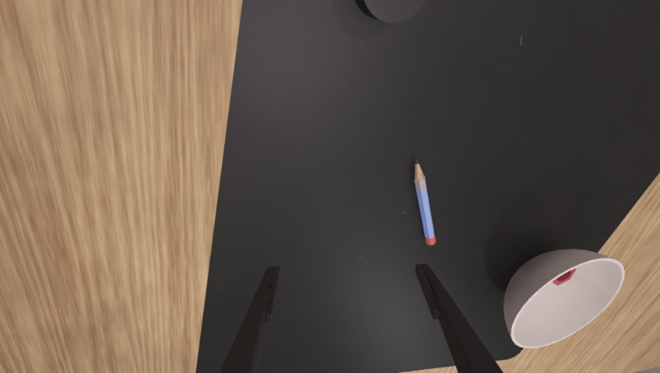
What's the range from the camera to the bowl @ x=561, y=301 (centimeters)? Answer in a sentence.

The bowl @ x=561, y=301 sits 39.6 cm from the camera.

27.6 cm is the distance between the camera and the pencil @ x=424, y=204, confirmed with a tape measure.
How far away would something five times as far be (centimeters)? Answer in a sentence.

That comes to 138 cm.

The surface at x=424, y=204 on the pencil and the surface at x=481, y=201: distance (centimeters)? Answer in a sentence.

From the surface at x=424, y=204 on the pencil to the surface at x=481, y=201 it is 6.3 cm.

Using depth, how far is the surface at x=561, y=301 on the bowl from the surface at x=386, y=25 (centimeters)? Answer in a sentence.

The distance from the surface at x=561, y=301 on the bowl to the surface at x=386, y=25 is 37.5 cm.

